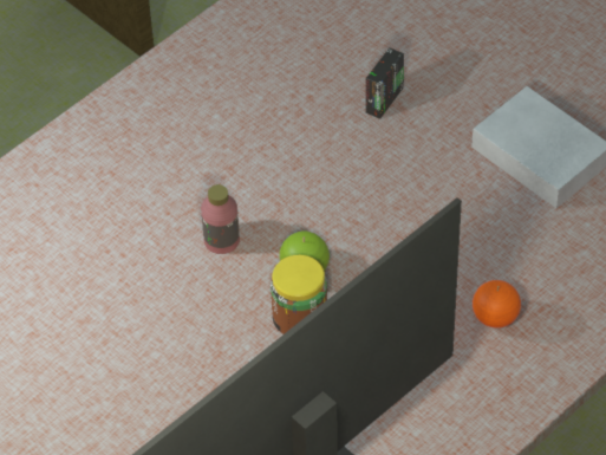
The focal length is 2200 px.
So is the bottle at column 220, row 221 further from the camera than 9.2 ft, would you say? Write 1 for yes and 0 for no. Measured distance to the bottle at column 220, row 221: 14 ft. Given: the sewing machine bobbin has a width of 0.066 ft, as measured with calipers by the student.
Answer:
1
